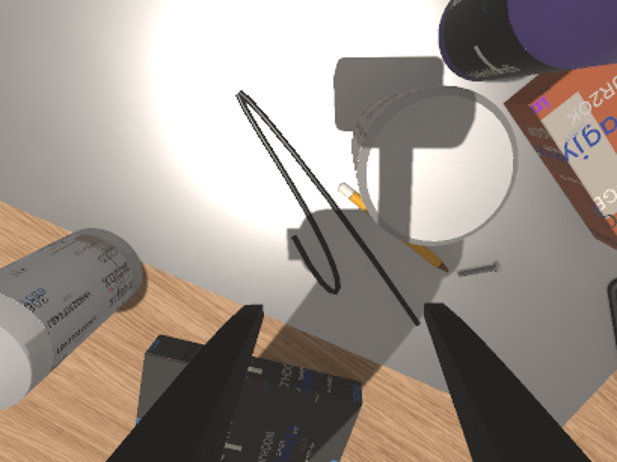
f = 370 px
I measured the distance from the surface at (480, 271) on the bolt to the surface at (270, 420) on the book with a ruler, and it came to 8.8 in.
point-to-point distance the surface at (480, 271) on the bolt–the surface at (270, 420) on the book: 8.8 in.
